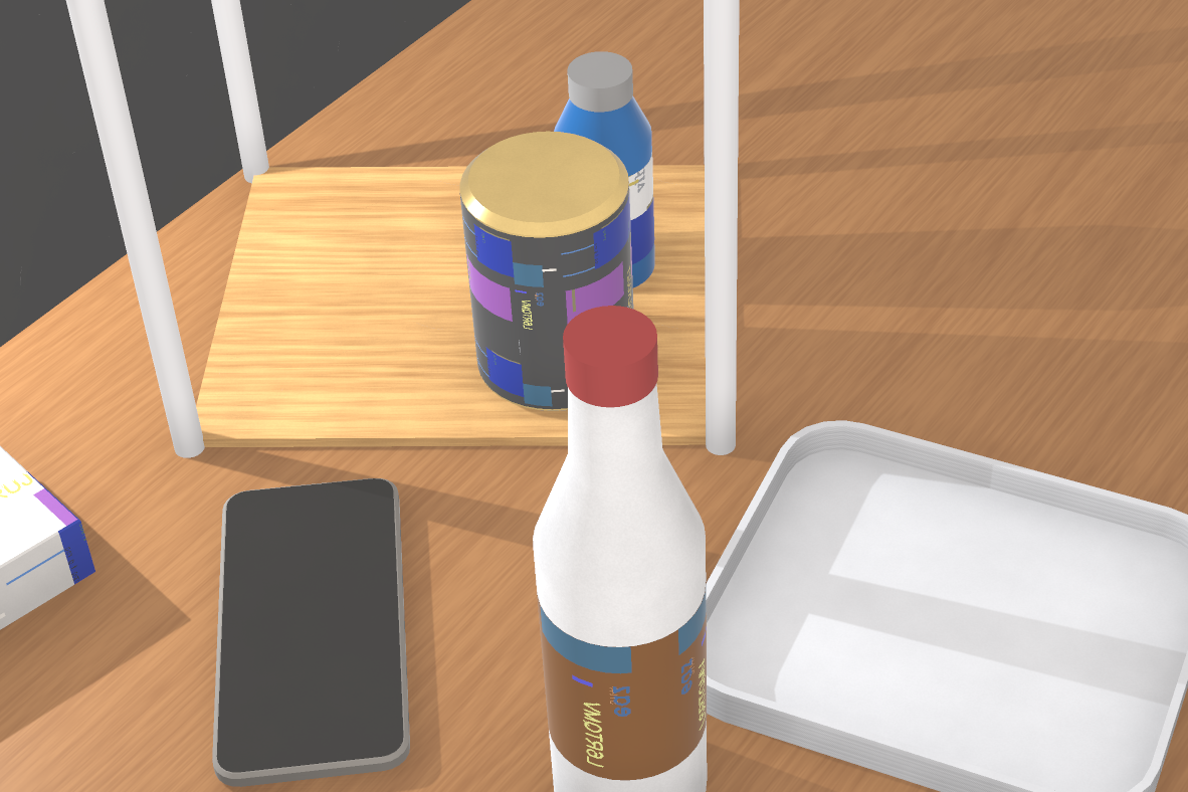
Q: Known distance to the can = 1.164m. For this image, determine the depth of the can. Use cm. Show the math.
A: Distance from the camera = 116.4 cm, as given
No estimate is needed, so the answer is 116.4 cm.
